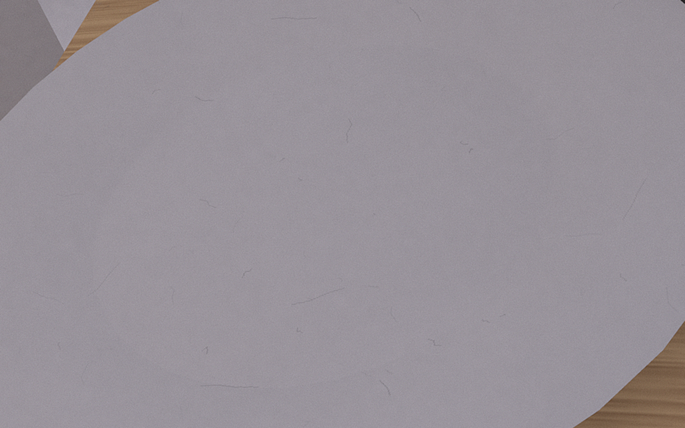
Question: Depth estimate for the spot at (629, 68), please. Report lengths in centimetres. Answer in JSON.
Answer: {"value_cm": 37.9}

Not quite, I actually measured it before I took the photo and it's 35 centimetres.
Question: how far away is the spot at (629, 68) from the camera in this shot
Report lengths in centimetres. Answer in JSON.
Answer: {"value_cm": 35}

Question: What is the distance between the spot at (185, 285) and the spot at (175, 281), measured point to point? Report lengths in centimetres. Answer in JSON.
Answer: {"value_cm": 0.4}

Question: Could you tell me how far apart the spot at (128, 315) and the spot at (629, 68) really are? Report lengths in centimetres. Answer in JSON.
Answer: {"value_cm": 15.6}

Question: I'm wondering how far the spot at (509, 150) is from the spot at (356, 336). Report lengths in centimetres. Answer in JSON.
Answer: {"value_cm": 7.4}

